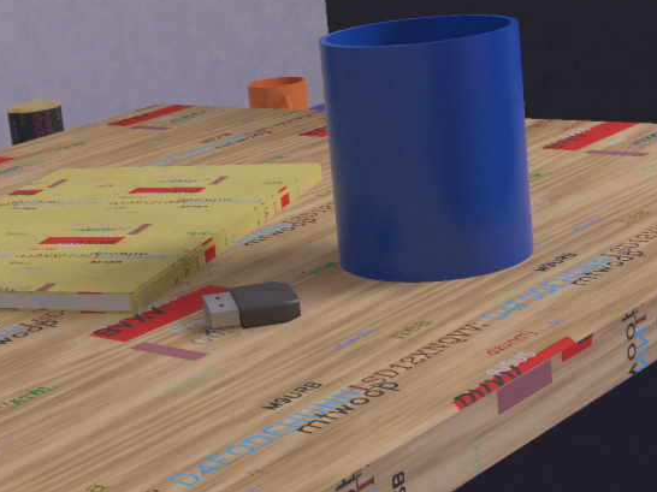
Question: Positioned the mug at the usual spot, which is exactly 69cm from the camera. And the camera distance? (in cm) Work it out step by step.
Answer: Distance: about 69.0 cm (as stated)
No estimate is needed, so the answer is 69.0 cm.
